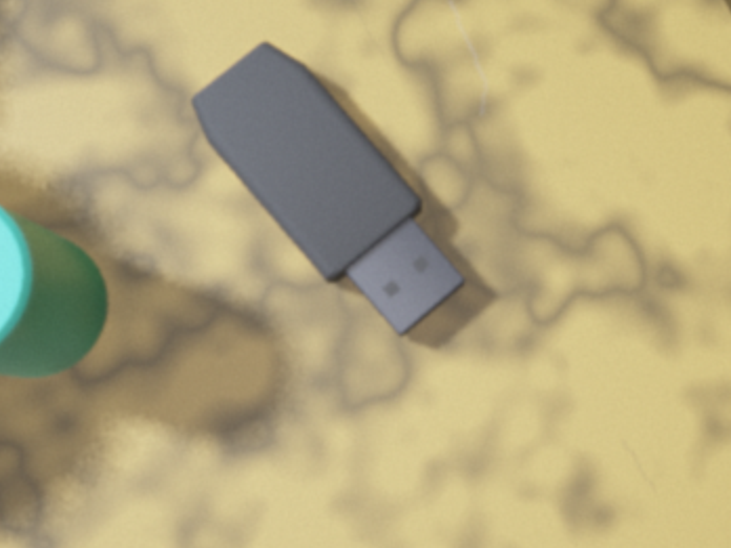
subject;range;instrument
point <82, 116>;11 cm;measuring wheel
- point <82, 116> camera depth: 11 cm
